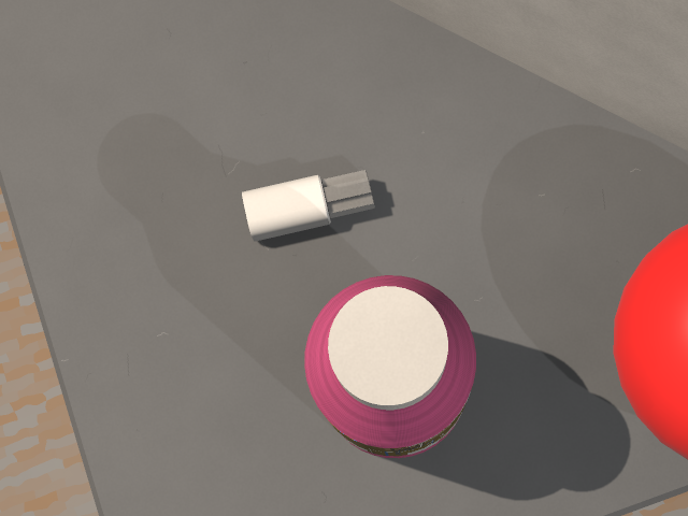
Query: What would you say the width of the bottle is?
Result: ~0.047 m
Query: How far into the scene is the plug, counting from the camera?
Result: ~0.411 m
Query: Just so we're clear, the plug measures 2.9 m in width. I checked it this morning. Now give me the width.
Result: It looks closer to 0.016 m, so I'd double-check that 2.9 m.
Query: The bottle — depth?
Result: ~0.32 m
